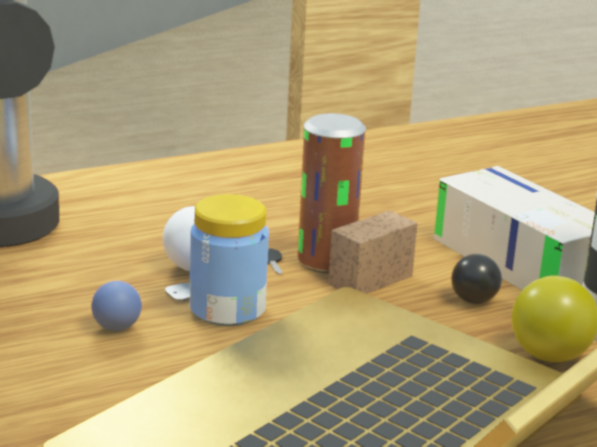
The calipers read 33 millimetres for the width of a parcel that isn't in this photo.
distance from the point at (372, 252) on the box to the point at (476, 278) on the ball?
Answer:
About 89 millimetres
